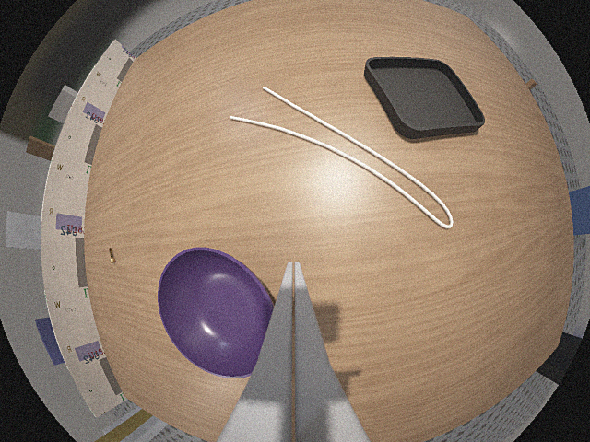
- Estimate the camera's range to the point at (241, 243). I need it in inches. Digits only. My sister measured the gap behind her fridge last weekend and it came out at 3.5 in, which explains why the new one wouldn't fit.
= 8.4
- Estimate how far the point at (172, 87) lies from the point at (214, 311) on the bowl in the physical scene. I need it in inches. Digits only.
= 16.5
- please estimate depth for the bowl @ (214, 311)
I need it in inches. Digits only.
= 8.1
